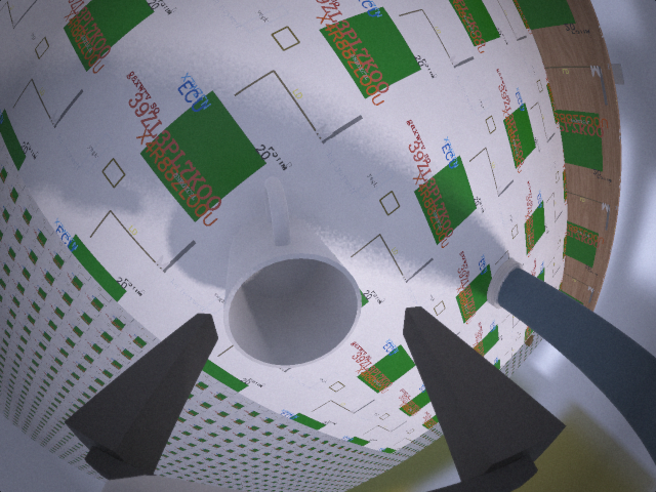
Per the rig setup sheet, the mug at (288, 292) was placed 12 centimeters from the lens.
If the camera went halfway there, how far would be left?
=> 6 centimeters
